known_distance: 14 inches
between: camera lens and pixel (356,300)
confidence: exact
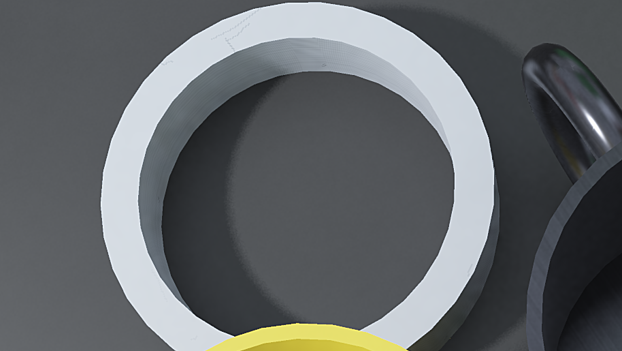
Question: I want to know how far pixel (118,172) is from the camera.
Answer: ~13.8 inches

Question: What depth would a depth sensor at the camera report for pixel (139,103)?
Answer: ~13.9 inches

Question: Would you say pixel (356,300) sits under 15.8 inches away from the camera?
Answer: Yes

